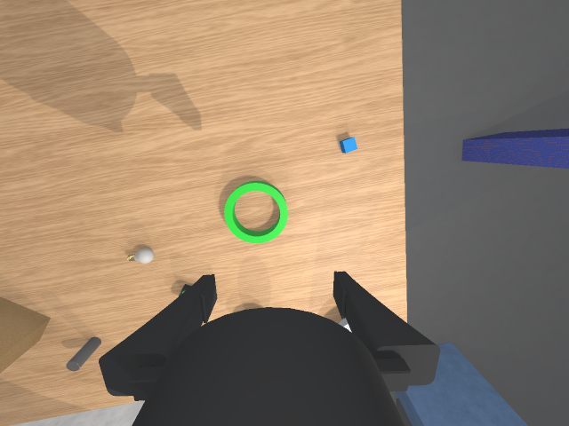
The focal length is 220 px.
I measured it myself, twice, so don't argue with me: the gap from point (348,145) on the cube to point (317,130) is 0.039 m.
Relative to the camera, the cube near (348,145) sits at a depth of 0.252 m.
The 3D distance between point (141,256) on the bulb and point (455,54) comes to 1.22 m.
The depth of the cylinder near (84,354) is 0.298 m.
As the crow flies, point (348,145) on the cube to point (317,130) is 0.039 m.
